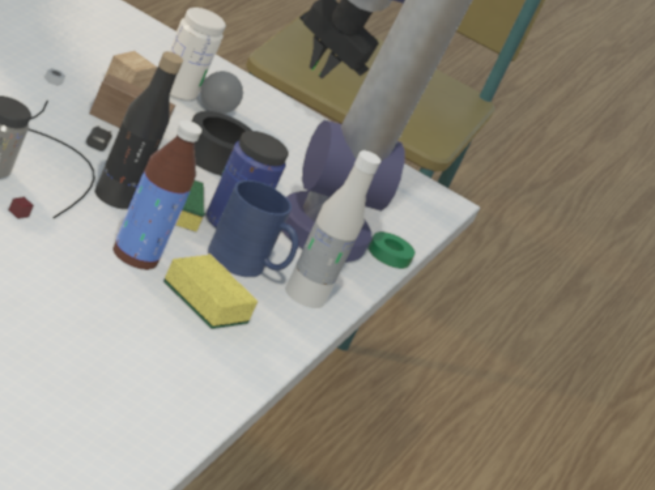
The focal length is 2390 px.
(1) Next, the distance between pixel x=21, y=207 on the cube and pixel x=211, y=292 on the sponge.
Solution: 0.28 m.
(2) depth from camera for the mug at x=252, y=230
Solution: 3.24 m.
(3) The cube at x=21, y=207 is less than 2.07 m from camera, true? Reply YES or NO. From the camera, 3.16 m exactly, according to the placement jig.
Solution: NO.
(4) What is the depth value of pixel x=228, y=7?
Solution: 5.97 m.
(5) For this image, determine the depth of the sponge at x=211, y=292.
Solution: 3.13 m.
